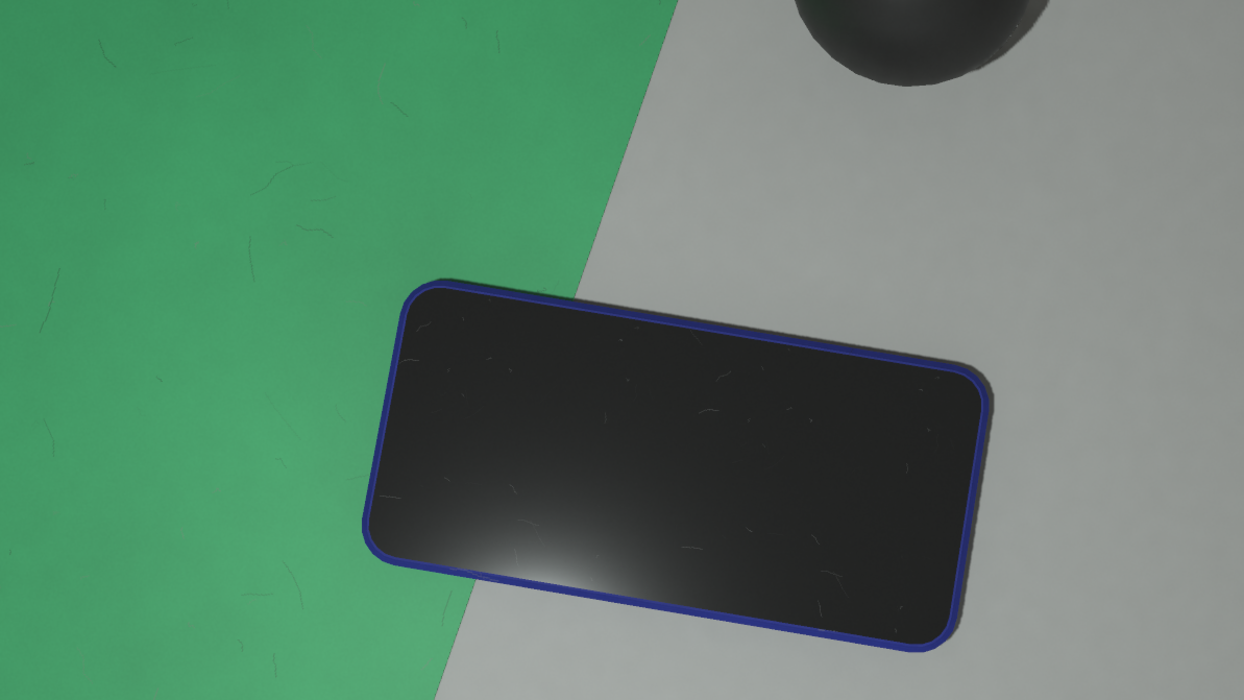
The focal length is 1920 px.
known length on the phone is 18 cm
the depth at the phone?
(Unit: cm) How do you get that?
Physical span ≈ 18.0 cm (your figure)
Edge pixels: (381, 416), (972, 515)
Apparent span = √((972 − 381)² + (515 − 416)²) = 599 px
Depth = focal length × physical span / apparent span = 1920 × 18.0 / 599 = 57.7 cm
